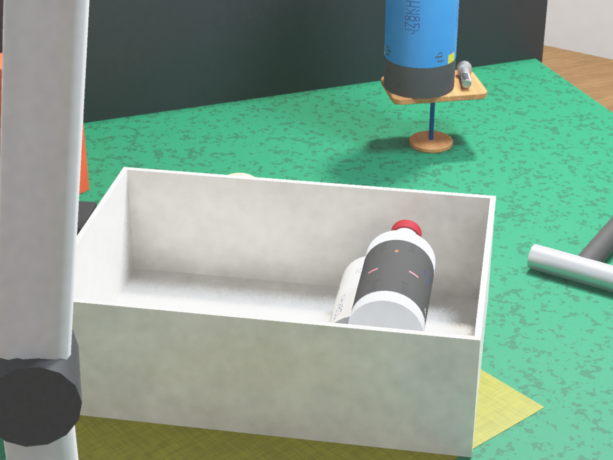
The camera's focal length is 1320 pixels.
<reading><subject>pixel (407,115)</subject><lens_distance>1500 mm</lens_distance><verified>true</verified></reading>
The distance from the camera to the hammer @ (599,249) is 1186 mm.
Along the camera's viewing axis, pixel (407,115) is 1500 mm out.
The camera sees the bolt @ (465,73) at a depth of 1389 mm.
